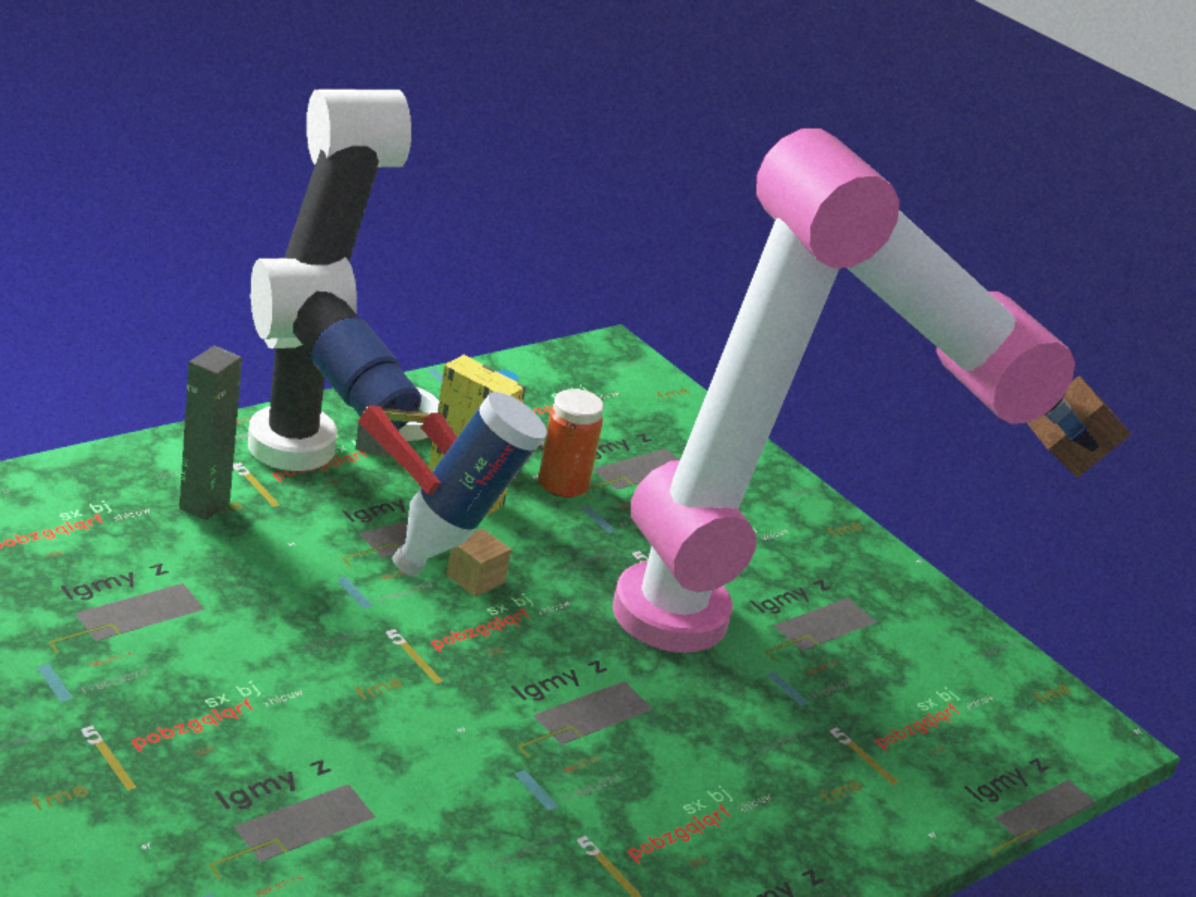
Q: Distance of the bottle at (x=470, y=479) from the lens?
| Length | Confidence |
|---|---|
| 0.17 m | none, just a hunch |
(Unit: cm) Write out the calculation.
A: Real size ≈ 20.2 cm
Endpoints: (402, 571), (524, 405)
Size in pixels = √((524 − 402)² + (571 − 405)²) = 206 px
Focal length ≈ 1800 px
Depth = focal length × real size ÷ size in pixels = 1800 × 20.2 ÷ 206 = 176.5 cm
